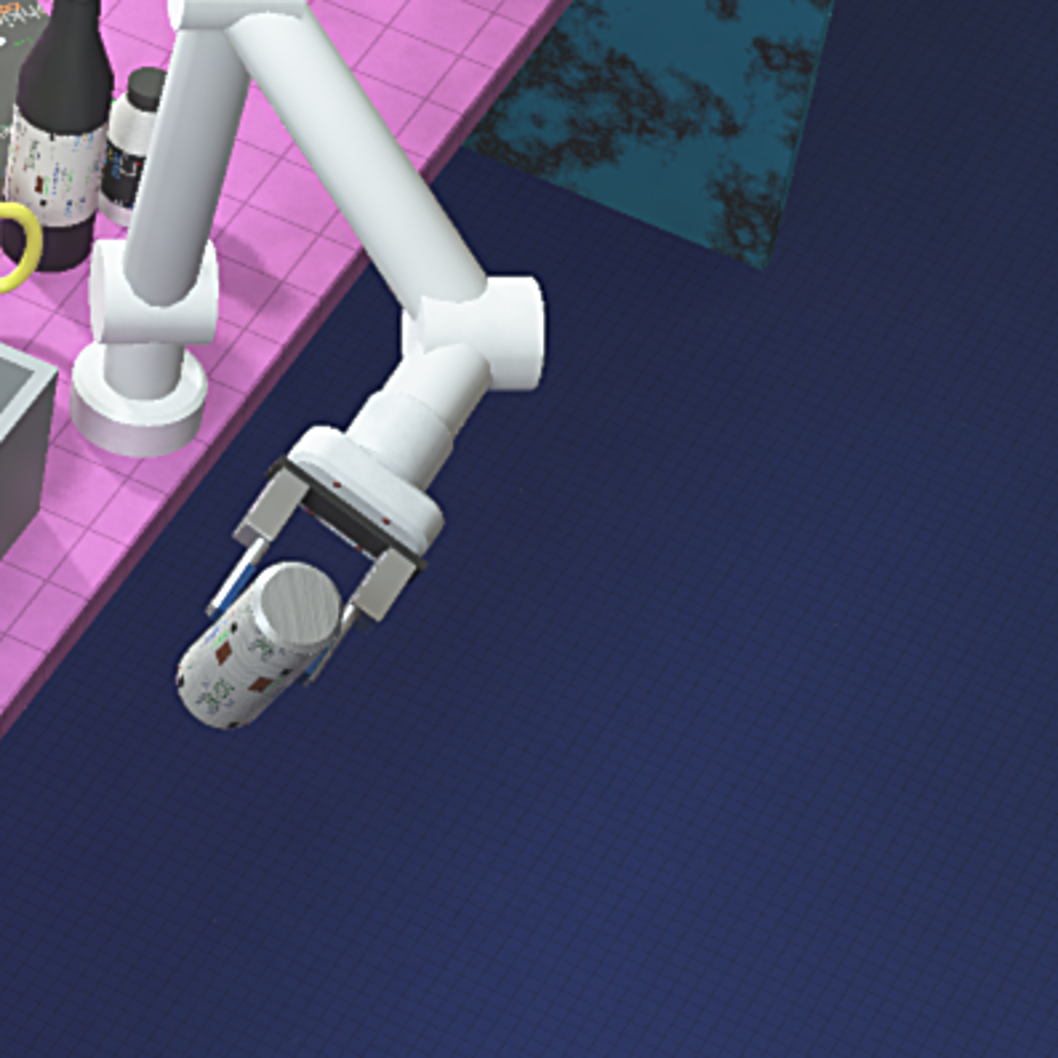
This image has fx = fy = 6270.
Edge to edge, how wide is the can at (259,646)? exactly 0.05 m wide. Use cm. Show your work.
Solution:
True span = 5.0 cm (from the question)
Answer: 5.0 cm
